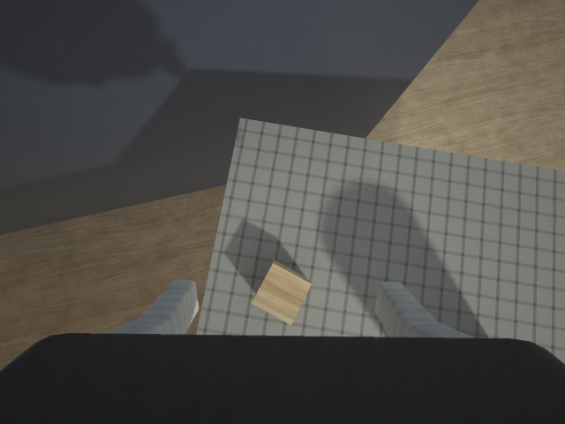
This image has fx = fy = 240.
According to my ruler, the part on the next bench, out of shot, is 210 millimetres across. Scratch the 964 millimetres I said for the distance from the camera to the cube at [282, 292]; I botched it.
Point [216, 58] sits 323 millimetres from the camera.
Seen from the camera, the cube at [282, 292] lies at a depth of 165 millimetres.
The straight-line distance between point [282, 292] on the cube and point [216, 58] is 321 millimetres.
